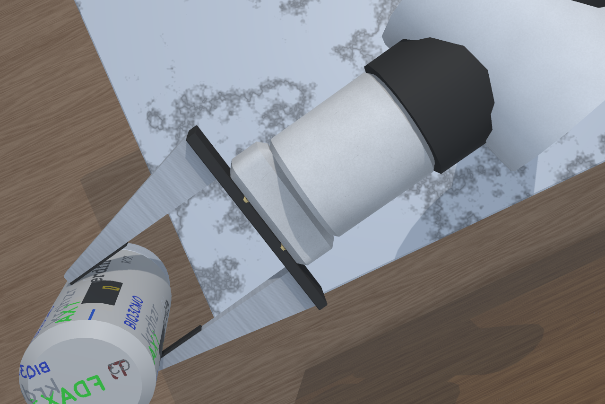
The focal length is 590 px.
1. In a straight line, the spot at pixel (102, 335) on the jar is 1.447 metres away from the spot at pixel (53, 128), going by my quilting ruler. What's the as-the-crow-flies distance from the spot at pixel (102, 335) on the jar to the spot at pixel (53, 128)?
1.447 metres
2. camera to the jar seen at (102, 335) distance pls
0.331 metres
